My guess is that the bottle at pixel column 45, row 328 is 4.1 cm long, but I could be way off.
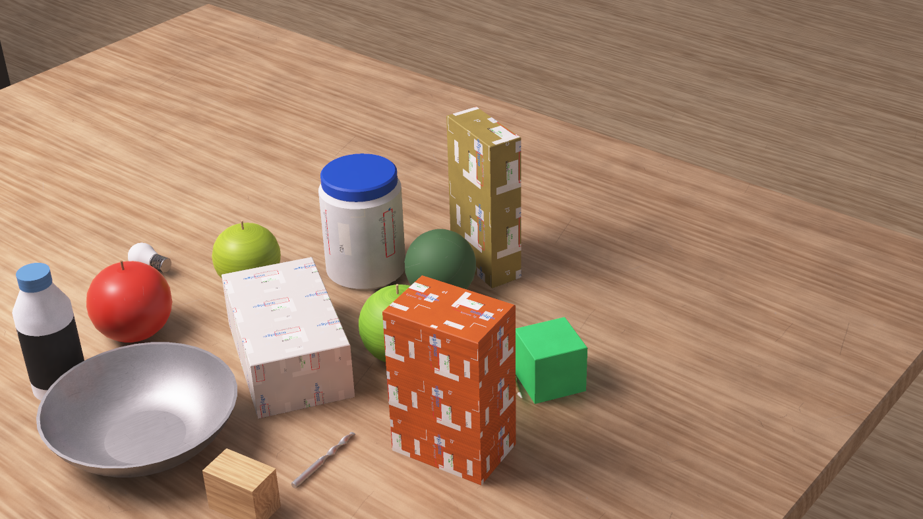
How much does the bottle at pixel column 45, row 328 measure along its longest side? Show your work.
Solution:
Depth ~ 120.0 cm
Opposite edges: (30, 263), (59, 378)
Apparent span = sqrt((59 - 30)**2 + (378 - 263)**2) = 119 px
Focal length ~ 1300 px
True span = depth * apparent span / focal length = 120.0 * 119 / 1300 = 11.0 cm
